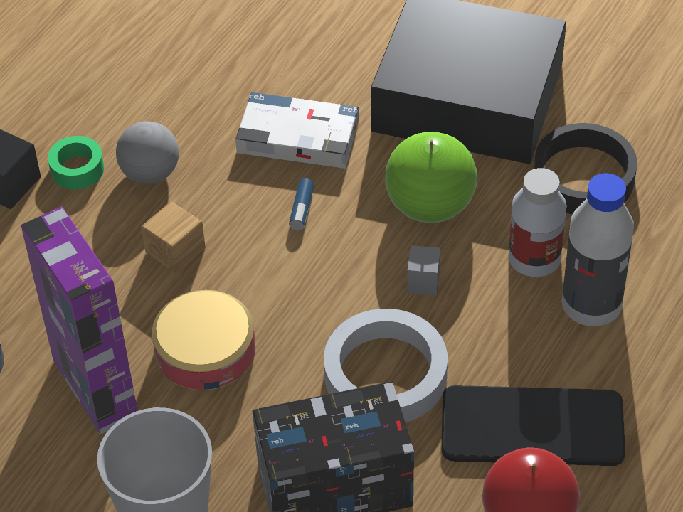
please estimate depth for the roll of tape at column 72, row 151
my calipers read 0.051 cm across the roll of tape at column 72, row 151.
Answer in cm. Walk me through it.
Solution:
0.051 cm can't be right, so I'll go by the picture.
Real span ≈ 4.7 cm
Edges: (50, 167), (101, 157)
Span in the image = √((101 - 50)² + (167 - 157)²) = 52 px
Focal length ≈ 1880 px
Depth = focal length × real span / span in the image = 1880 × 4.7 / 52 = 169.9 cm
